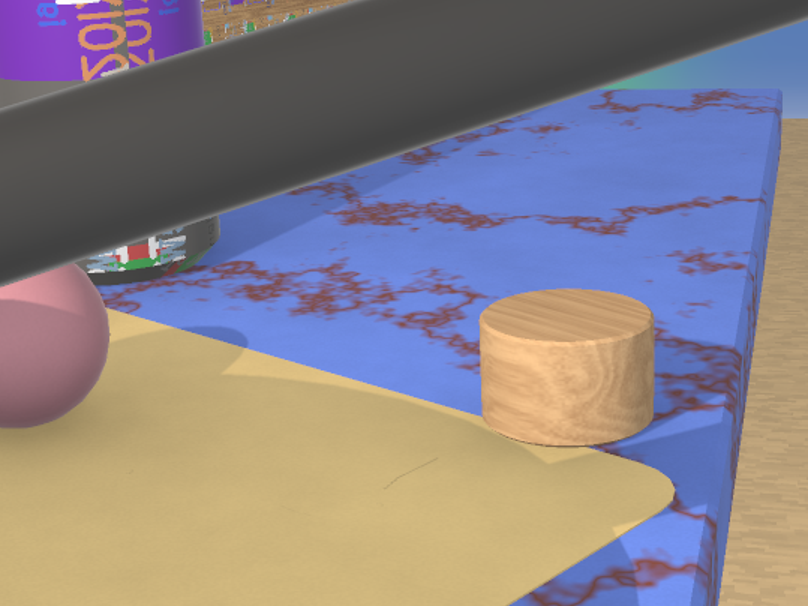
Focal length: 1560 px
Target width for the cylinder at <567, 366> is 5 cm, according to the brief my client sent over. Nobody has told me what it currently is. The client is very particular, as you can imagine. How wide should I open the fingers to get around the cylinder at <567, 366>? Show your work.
Depth ~ 33.7 cm
Endpoints: (481, 368), (652, 368)
Apparent size = 652 - 481 = 171 px
True size = depth * apparent size / focal length = 33.7 * 171 / 1560 = 3.7 cm
